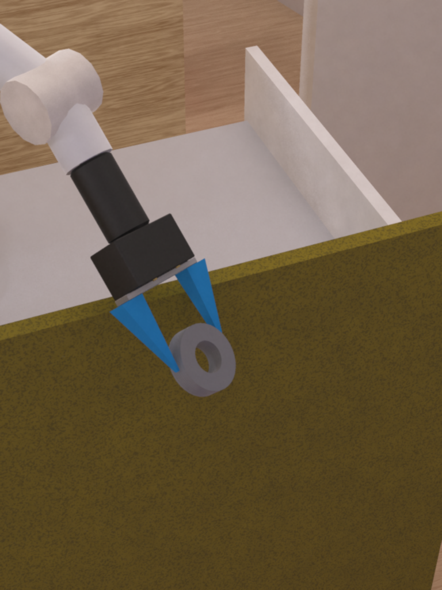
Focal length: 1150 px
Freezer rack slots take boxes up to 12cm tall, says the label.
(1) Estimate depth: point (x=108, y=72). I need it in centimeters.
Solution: 216.2
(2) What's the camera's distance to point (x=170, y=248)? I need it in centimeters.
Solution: 107.5
